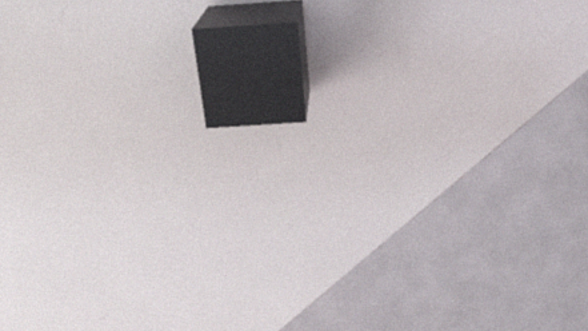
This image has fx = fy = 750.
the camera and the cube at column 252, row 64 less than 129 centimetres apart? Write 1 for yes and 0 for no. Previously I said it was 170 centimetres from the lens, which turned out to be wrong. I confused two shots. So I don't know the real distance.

1

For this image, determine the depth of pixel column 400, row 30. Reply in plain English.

The z-distance from the camera to pixel column 400, row 30 is 34 centimetres.

